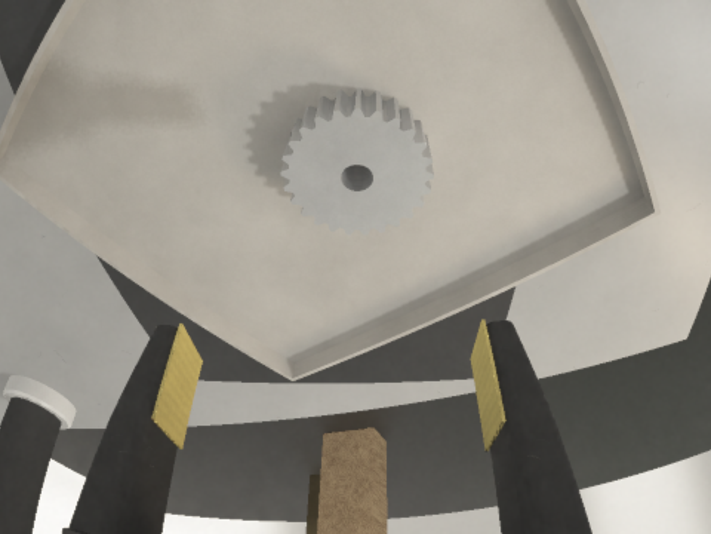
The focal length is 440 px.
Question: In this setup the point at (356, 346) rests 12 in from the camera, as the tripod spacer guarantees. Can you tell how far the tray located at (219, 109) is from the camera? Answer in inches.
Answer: 7.4 in

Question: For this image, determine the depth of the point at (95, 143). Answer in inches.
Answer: 7.8 in

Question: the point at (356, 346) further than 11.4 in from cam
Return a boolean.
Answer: True

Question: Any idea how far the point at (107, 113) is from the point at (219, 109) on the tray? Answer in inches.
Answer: 2.4 in

